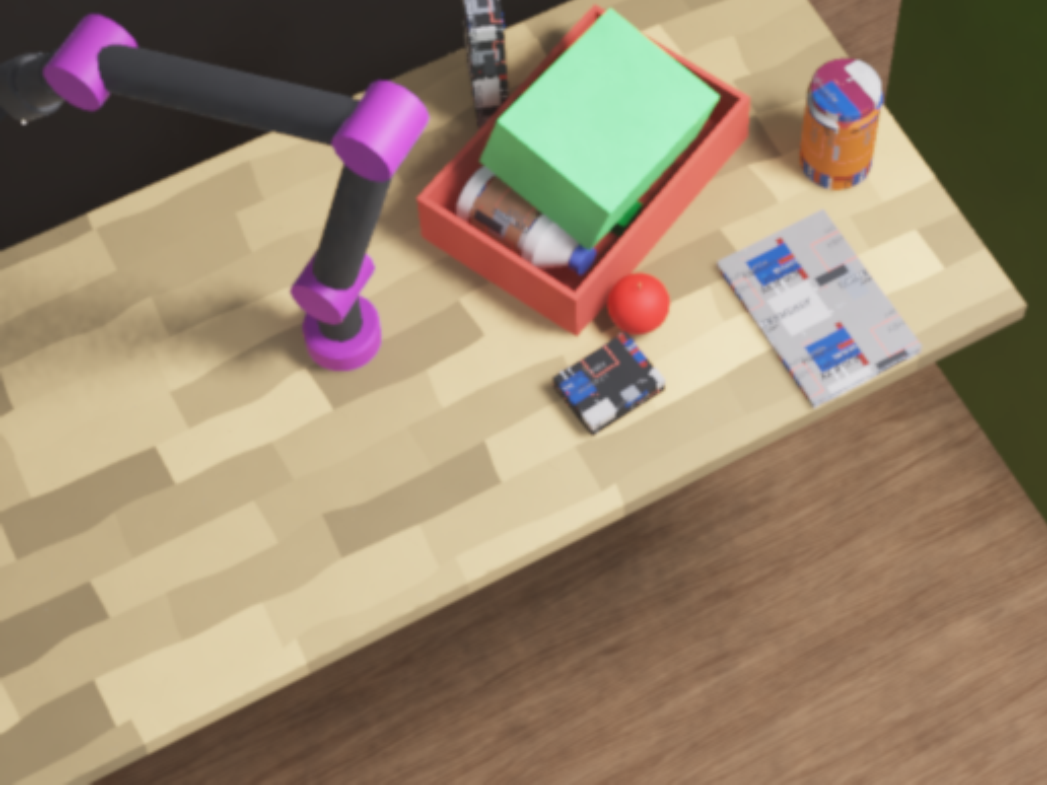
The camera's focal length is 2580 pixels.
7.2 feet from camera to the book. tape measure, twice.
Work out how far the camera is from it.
7.2 feet

